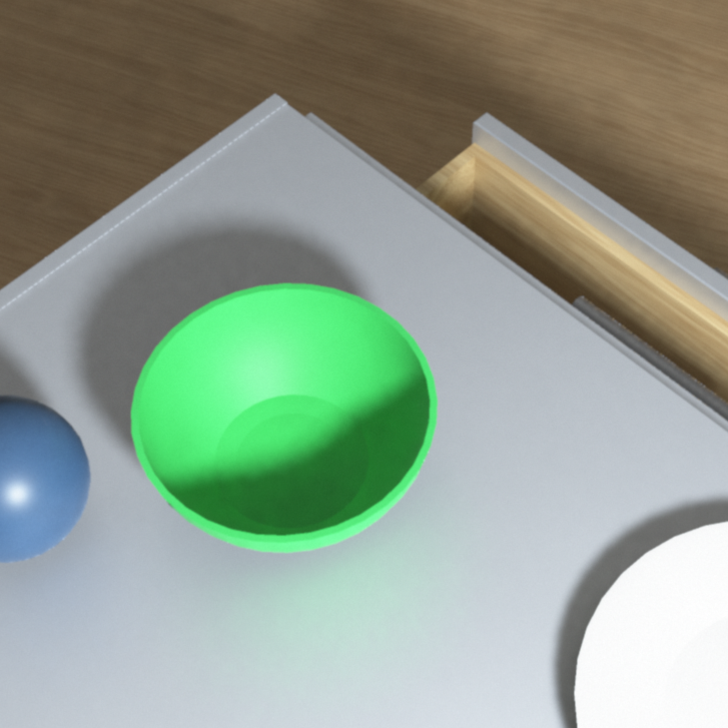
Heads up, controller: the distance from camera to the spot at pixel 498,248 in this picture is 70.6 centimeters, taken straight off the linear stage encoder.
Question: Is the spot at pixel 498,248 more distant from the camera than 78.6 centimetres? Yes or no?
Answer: no

